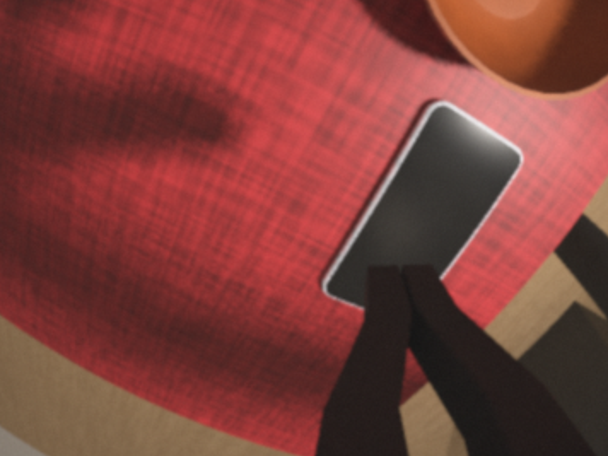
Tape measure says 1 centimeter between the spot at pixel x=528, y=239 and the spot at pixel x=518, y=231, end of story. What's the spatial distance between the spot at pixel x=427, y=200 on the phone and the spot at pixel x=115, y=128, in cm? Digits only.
15.7
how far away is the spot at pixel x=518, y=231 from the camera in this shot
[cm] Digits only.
17.9
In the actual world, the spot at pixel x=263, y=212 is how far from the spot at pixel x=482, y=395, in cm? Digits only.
14.8
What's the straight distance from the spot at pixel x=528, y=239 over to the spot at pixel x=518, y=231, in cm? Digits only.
1
